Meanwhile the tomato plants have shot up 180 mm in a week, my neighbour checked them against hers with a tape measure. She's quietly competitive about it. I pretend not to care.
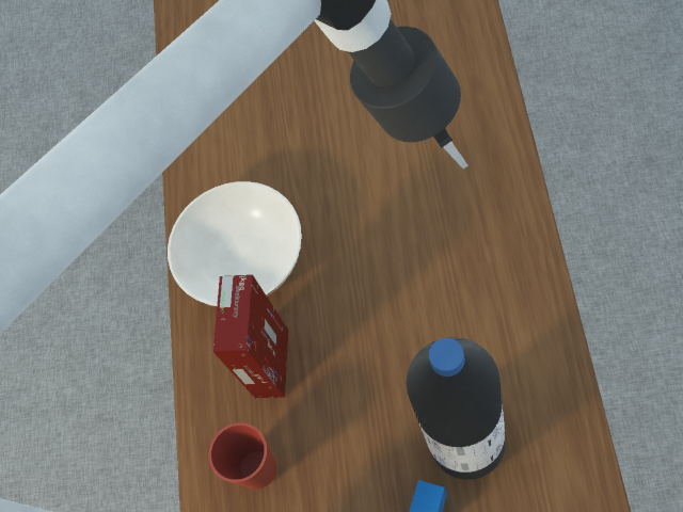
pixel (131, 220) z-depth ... 2392 mm.
